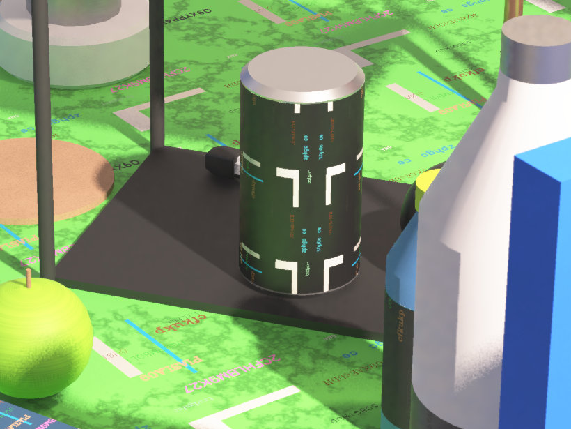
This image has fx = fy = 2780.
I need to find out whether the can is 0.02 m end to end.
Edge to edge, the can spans 0.07 m.
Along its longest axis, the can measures 0.13 m.
